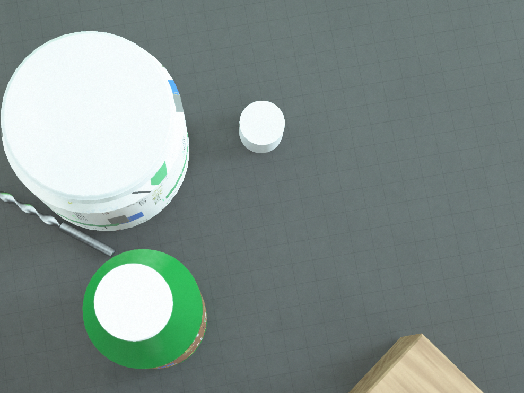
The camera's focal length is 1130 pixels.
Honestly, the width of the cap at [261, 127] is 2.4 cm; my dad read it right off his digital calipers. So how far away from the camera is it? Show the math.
Actual size ~ 2.4 cm (given)
Edges: (239, 127), (284, 127)
Size in the image = 284 - 239 = 45 px
Distance = focal length * actual size / size in the image = 1130 * 2.4 / 45 = 60.3 cm
